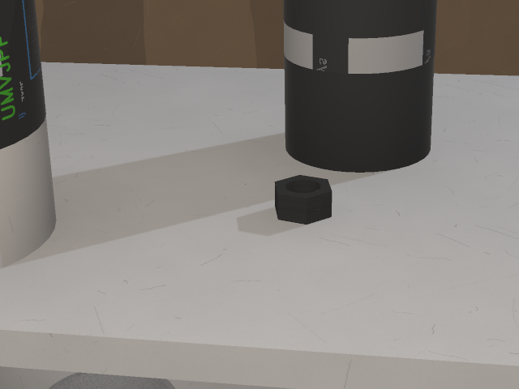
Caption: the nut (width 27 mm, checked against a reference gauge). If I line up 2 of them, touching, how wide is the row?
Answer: 54 mm.
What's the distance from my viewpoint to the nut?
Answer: 534 mm.
